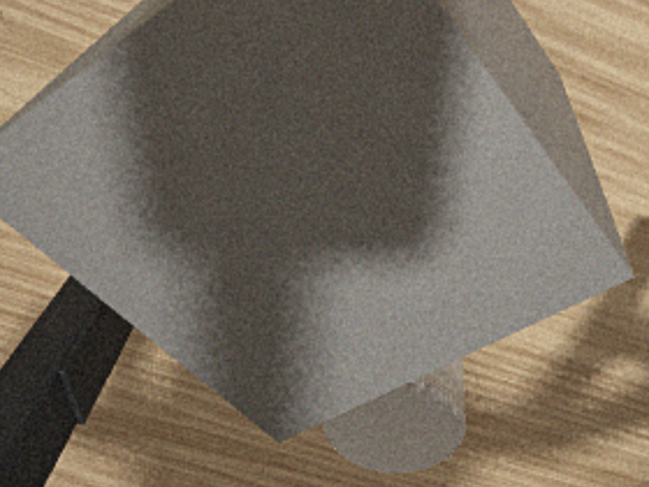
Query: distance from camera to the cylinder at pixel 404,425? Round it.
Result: 0.16 metres
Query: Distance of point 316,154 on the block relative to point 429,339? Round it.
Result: 0.03 metres
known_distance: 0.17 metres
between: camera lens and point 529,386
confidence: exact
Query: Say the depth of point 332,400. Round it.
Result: 0.1 metres
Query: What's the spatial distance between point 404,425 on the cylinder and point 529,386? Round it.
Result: 0.04 metres
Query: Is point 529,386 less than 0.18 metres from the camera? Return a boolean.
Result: true
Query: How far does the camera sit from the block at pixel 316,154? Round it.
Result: 0.07 metres
